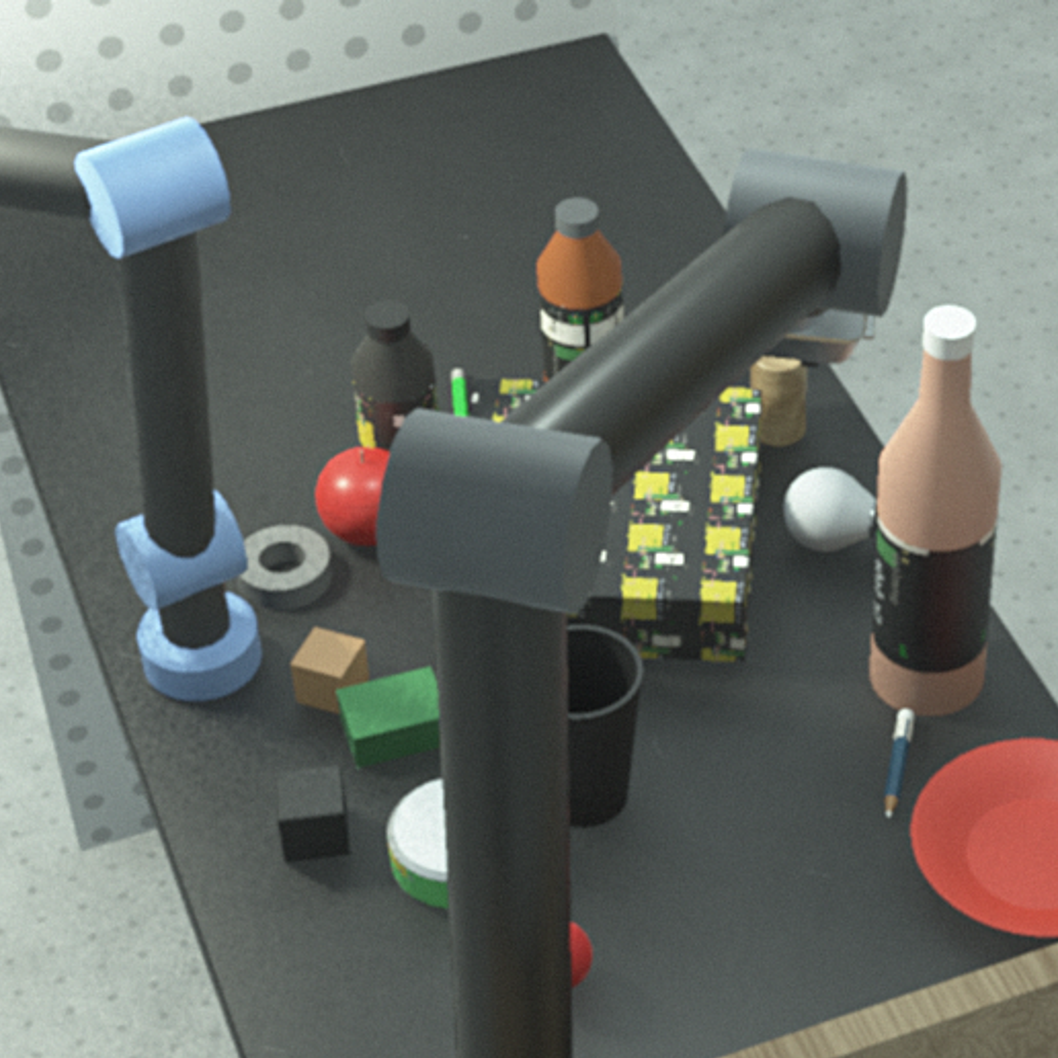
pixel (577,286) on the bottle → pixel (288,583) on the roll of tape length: 0.29 m.
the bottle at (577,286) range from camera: 2.03 m.
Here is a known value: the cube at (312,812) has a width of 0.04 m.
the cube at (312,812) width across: 0.04 m.
